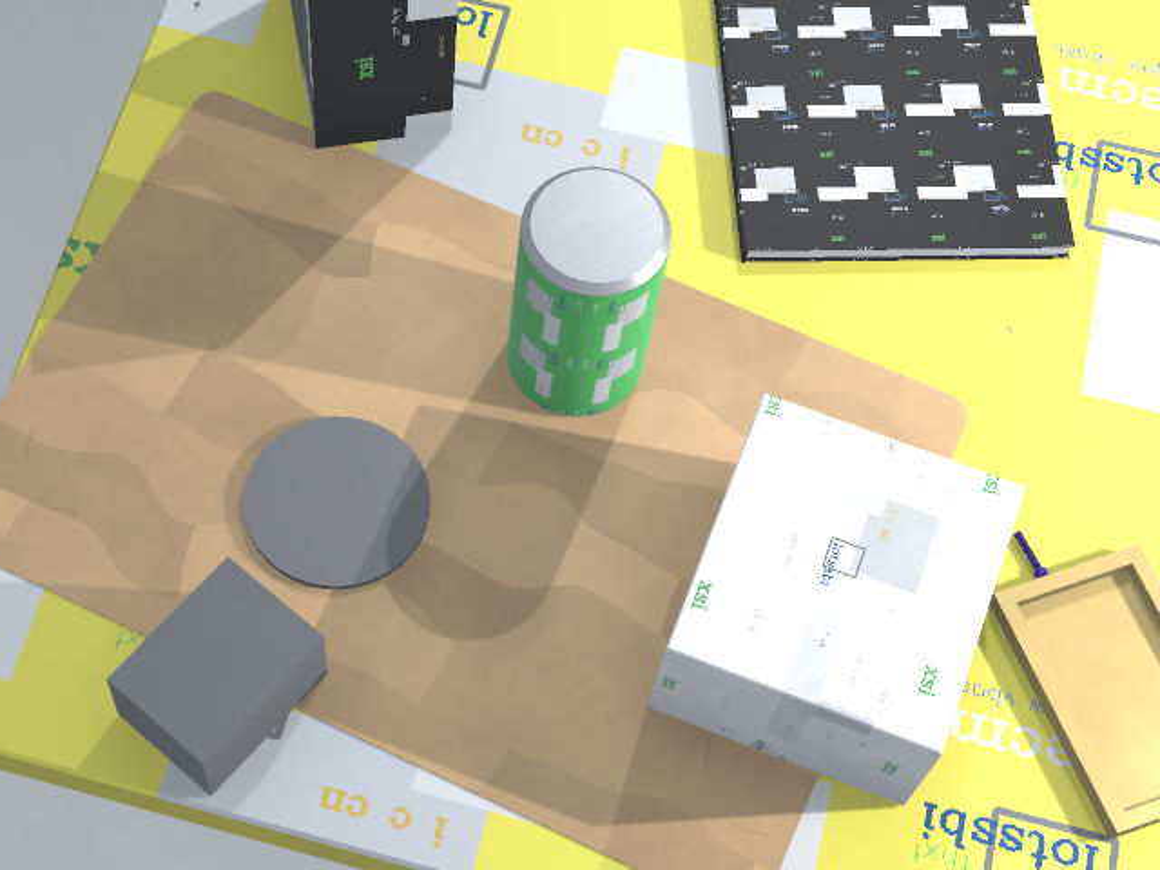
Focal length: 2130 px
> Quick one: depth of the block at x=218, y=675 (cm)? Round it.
91
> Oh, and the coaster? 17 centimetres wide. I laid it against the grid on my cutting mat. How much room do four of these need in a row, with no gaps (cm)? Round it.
68
